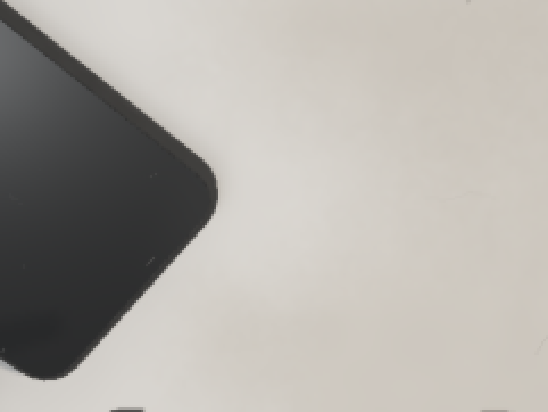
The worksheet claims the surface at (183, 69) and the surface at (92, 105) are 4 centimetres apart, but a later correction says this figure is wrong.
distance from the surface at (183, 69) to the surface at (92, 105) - 2.2 centimetres.
